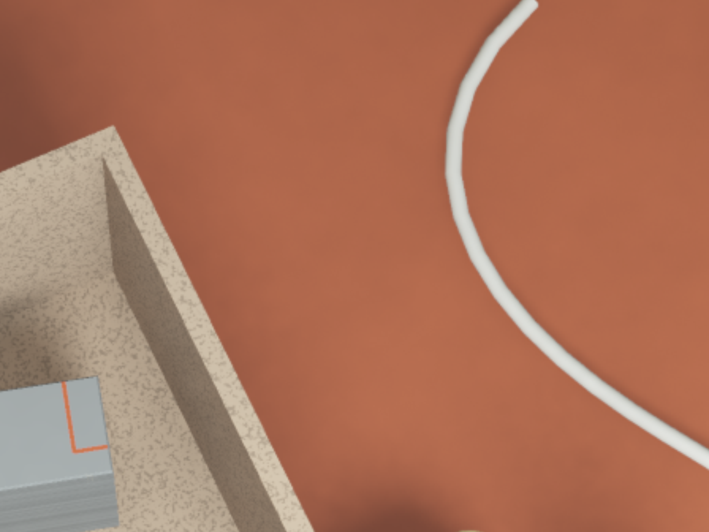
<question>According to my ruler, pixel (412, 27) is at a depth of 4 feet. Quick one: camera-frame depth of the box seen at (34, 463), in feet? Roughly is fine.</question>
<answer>4</answer>
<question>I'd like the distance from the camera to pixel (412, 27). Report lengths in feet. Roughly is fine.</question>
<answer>4</answer>
